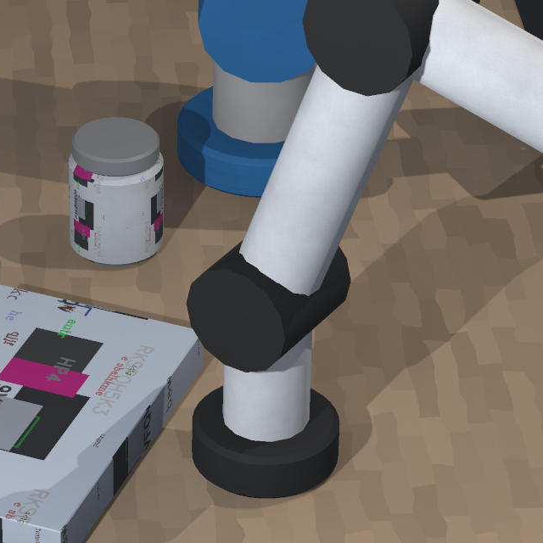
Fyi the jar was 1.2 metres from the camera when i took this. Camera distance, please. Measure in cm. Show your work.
Distance from the camera = 120.0 cm (given)
So the depth is 120.0 cm.
